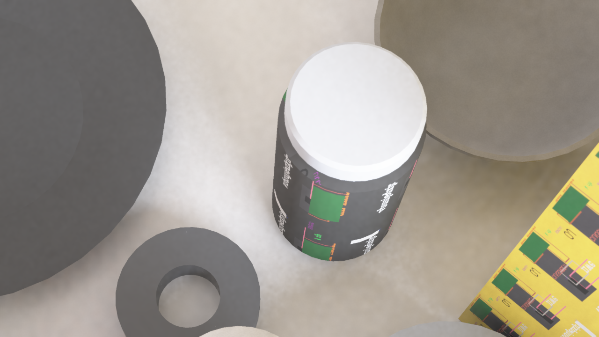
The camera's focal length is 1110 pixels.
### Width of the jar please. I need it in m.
0.063

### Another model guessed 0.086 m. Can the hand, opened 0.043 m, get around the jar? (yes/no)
No.

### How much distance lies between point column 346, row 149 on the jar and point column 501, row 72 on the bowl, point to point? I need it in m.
0.191

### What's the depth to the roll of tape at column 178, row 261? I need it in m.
0.559

